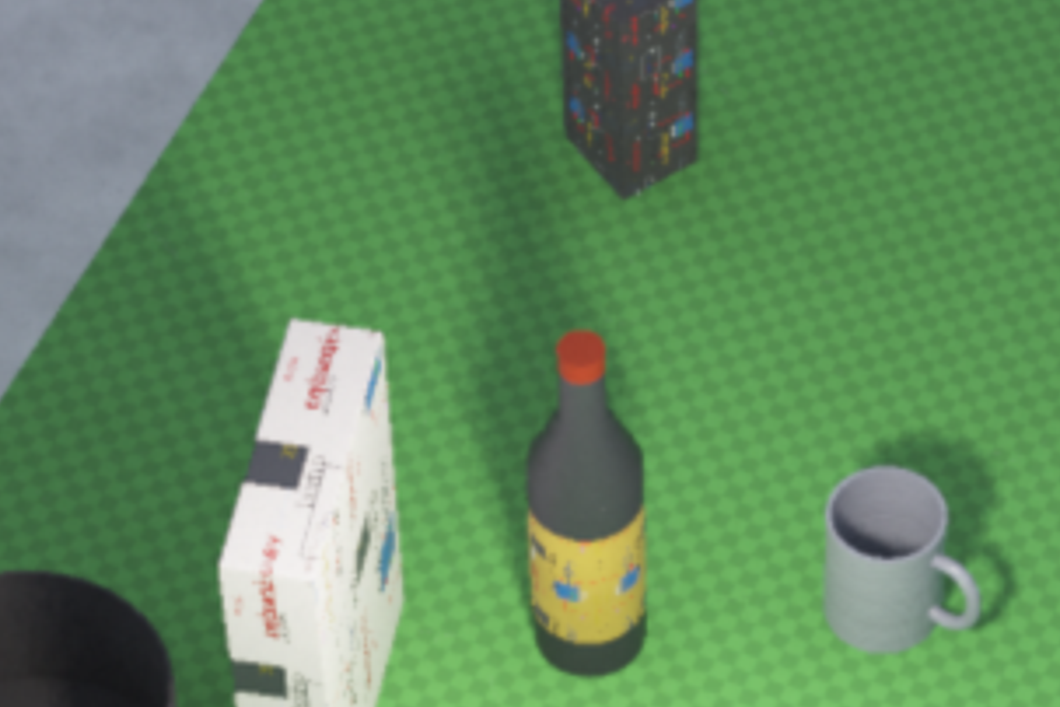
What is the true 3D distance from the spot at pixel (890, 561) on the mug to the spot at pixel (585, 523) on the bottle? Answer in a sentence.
My estimate is 0.21 m.
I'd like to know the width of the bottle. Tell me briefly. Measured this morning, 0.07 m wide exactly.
0.07 m wide.
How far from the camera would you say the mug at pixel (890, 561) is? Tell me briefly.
3.43 m.
